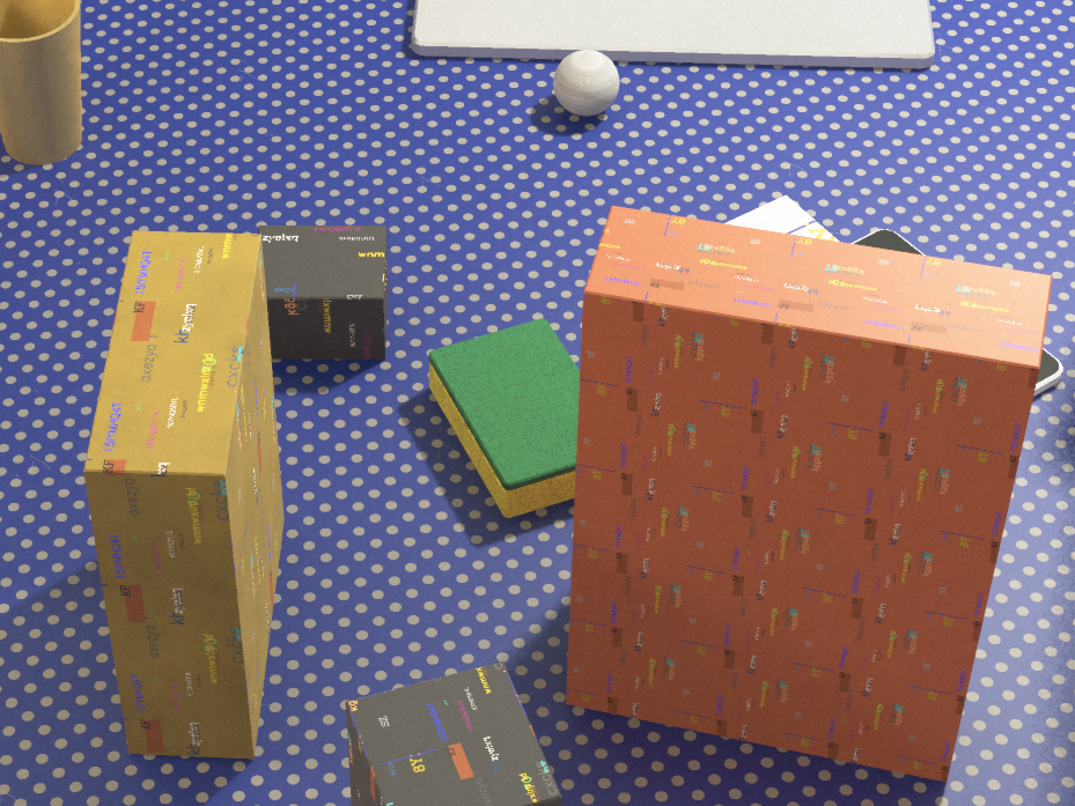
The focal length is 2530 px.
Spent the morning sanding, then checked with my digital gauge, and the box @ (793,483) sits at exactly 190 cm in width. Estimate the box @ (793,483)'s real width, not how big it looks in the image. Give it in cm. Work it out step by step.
190 cm can't be right, so I'll go by the picture.
Depth ~ 112.0 cm
Edges: (576, 461), (1002, 529)
Apparent size = sqrt((1002 - 576)**2 + (529 - 461)**2) = 431 px
Physical size = depth * apparent size / focal length = 112.0 * 431 / 2530 = 19.1 cm
